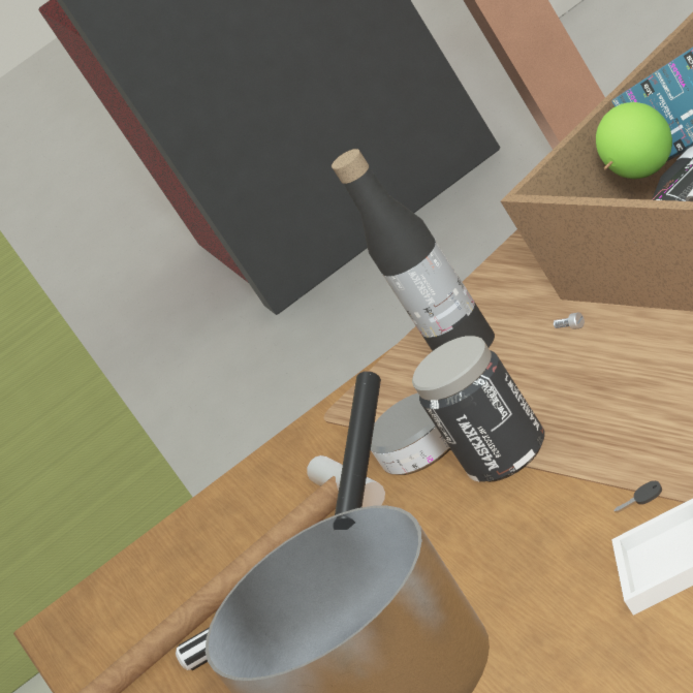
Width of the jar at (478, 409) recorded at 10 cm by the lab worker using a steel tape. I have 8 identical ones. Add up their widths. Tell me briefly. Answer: That would be 80 cm.
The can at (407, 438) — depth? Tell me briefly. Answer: The camera is 324 cm from the can at (407, 438).
